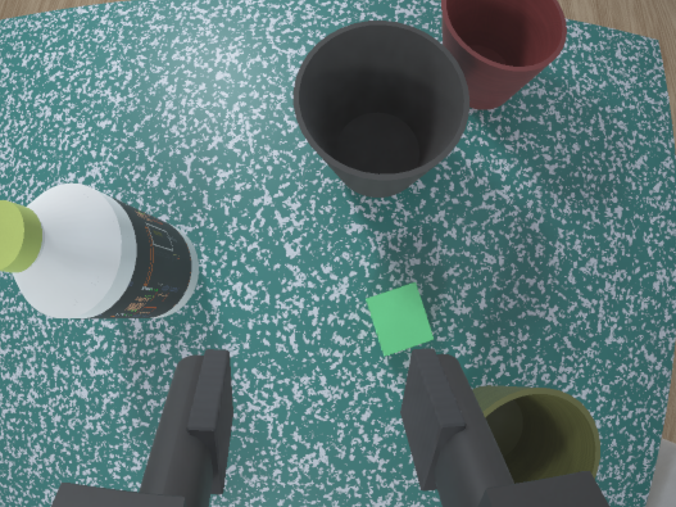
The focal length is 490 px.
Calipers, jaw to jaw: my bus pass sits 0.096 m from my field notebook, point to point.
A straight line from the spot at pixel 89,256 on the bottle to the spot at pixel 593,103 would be 0.36 m long.
